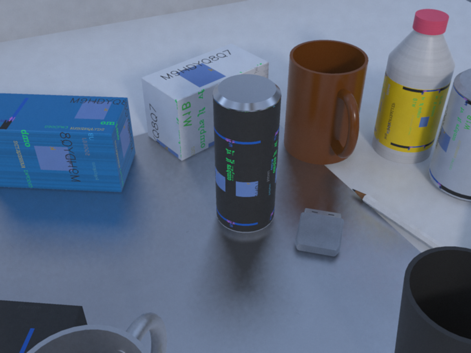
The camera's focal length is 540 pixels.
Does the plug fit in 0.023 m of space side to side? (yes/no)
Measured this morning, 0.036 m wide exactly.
no

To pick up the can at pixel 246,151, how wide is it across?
about 0.048 m

